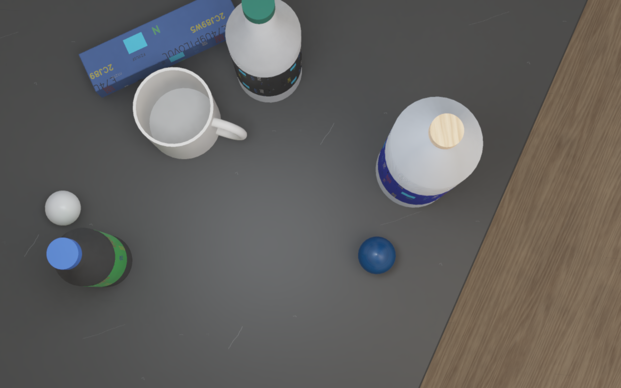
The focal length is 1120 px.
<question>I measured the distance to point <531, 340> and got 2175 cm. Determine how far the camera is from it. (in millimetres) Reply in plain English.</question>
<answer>Roughly 2175 millimetres. The 2175 cm figure must have the wrong number or unit.</answer>
